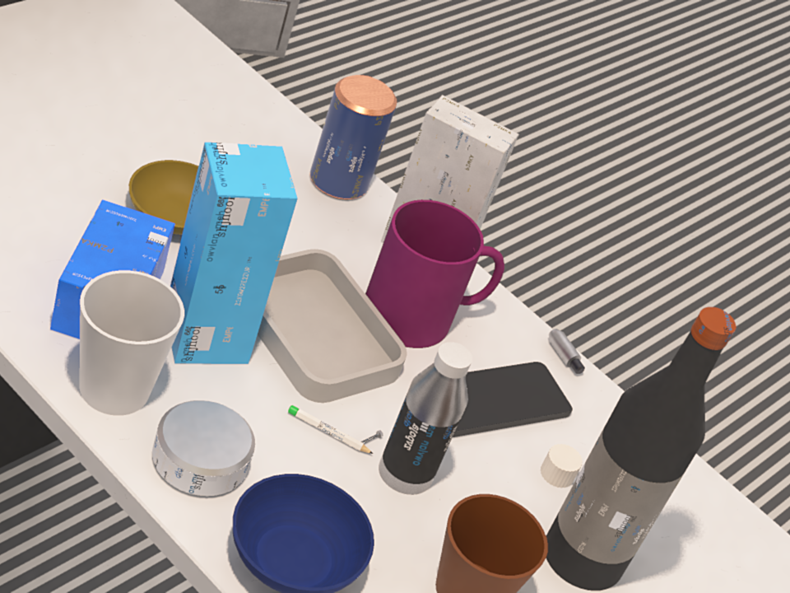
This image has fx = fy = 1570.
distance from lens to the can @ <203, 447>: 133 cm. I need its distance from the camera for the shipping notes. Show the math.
Depth = 133.0 cm (as stated)
No estimate is needed, so the answer is 133.0 cm.
